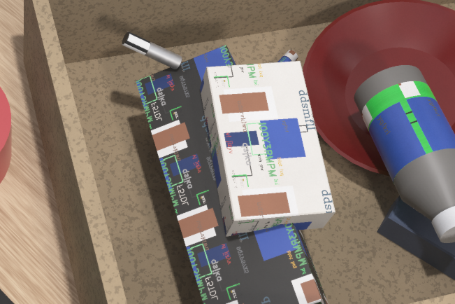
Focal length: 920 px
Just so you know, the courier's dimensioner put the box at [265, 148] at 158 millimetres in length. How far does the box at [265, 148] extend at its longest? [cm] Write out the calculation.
Actual size ~ 15.8 cm (as stated)
So the length is 15.8 cm.
